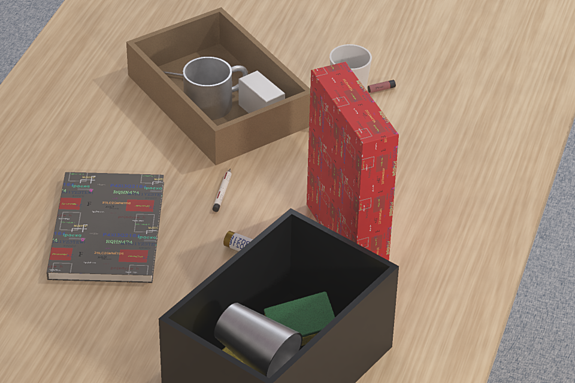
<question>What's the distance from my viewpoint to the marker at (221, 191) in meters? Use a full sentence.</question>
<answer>Measured from the camera, the marker at (221, 191) is 2.8 meters away.</answer>
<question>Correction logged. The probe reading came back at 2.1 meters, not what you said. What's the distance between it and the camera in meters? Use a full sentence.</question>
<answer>Seen from the camera, the marker at (221, 191) lies at a depth of 2.1 meters.</answer>
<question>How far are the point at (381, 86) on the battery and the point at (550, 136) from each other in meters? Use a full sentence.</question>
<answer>Taking depth into account, the point at (381, 86) on the battery and the point at (550, 136) are 0.2 meters apart.</answer>
